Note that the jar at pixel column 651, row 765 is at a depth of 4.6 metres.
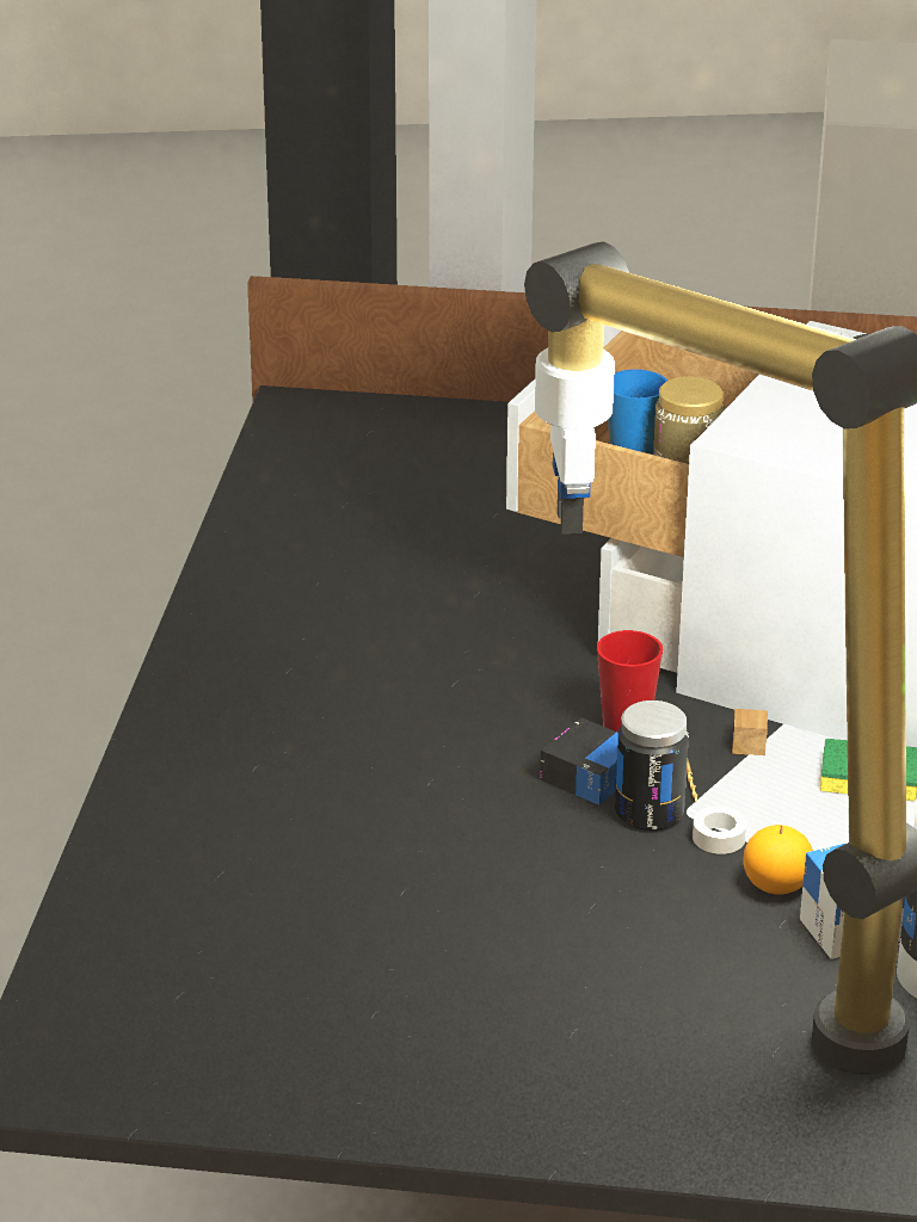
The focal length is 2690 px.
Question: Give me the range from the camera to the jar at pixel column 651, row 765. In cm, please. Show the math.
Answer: Distance from the camera = 460.0 cm (as stated)
There's nothing to calculate: the depth is 460.0 cm.
